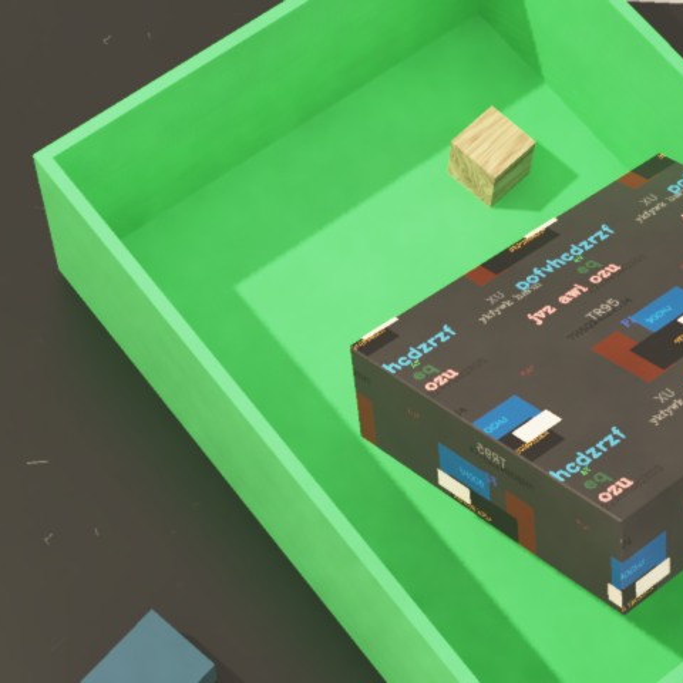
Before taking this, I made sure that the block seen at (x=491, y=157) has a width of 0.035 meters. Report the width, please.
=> 0.035 meters.
